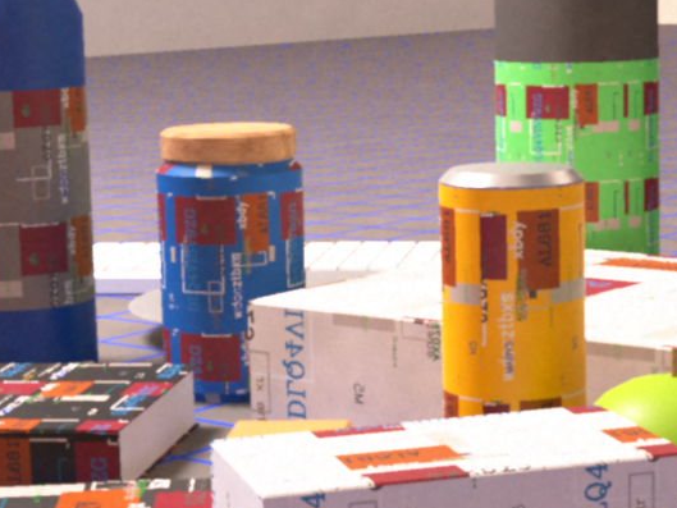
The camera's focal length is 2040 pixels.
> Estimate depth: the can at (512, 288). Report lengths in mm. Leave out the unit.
725
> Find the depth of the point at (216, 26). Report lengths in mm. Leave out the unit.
5048
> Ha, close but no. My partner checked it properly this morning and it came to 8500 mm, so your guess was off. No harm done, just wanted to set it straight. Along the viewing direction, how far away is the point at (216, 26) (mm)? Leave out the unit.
8500
